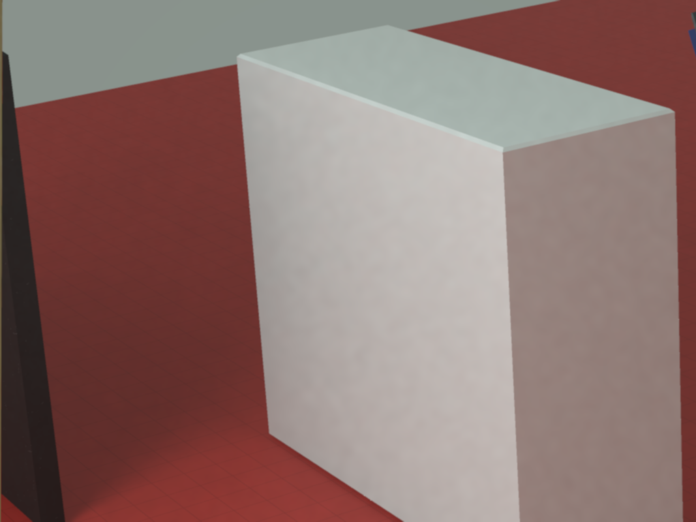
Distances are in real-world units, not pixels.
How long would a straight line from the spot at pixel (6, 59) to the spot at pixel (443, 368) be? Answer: It's about 2.1 ft.
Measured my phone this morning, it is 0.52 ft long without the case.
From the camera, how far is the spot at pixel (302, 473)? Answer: 9.4 ft.
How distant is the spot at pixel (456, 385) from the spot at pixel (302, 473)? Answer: Around 1.4 ft.
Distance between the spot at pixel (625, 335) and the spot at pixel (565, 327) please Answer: Close to 0.3 ft.
